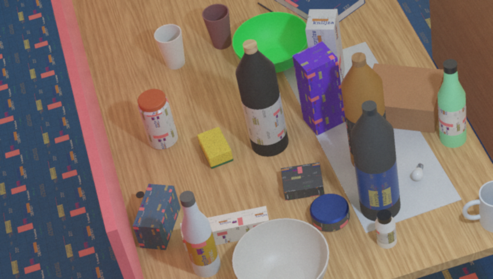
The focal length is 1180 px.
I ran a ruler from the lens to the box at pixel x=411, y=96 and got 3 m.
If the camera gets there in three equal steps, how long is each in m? 1
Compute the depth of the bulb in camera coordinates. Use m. 2.89
